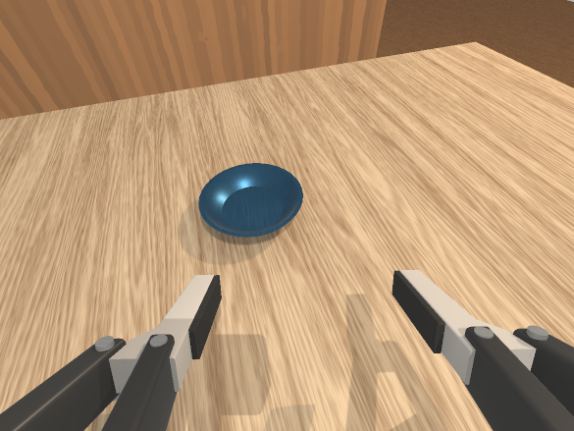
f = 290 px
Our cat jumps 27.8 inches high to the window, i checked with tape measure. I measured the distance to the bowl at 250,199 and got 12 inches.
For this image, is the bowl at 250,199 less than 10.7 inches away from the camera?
no

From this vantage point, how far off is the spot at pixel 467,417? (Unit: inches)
The camera sees the spot at pixel 467,417 at a depth of 7.1 inches.

